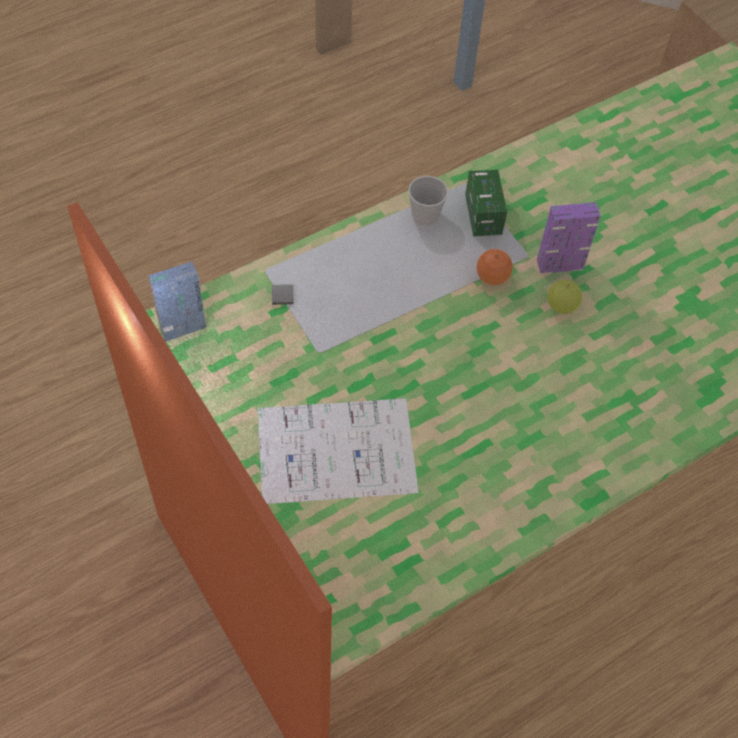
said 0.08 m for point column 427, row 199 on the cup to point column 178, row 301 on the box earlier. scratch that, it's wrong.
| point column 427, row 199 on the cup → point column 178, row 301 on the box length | 0.64 m |
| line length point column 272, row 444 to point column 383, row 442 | 0.22 m |
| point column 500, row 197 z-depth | 2.44 m |
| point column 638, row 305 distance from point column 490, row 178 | 0.43 m |
